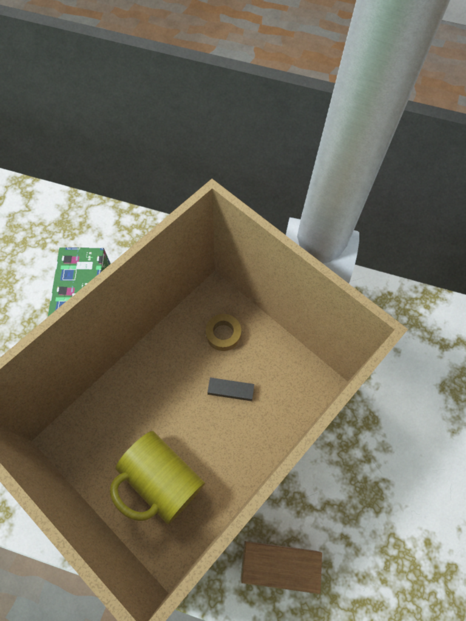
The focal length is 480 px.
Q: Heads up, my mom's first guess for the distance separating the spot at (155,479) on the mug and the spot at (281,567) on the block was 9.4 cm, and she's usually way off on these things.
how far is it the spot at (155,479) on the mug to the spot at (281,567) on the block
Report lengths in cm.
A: 19 centimeters
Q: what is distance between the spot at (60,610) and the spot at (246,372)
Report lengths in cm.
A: 112.1 centimeters
